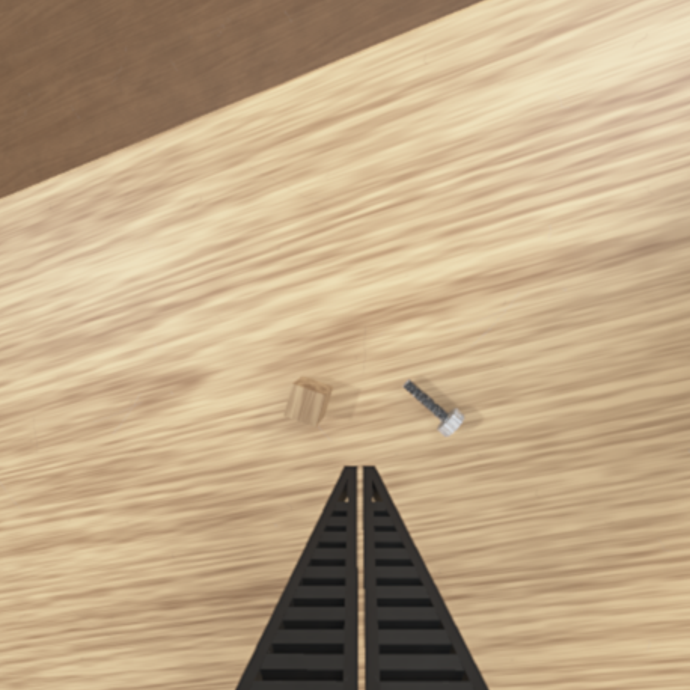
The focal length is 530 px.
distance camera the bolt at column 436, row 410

260mm

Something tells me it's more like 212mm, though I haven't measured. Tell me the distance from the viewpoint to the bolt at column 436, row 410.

260mm

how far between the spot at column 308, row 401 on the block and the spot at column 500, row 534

123mm

